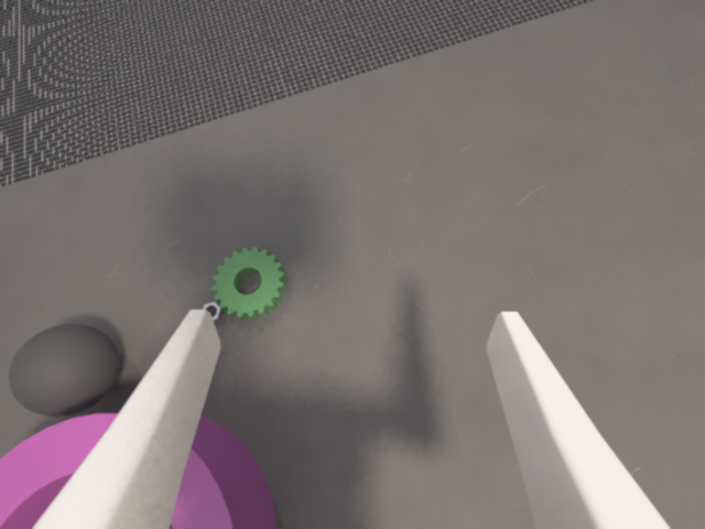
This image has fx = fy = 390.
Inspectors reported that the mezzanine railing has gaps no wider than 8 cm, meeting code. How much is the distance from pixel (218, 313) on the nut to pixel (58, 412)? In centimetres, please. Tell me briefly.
About 7.9 cm, straight-line.
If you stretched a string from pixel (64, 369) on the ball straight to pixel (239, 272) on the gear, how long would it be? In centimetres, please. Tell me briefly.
Just about 8.7 cm.
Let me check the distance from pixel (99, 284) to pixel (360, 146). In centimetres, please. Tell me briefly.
Looks like 17.5 cm.
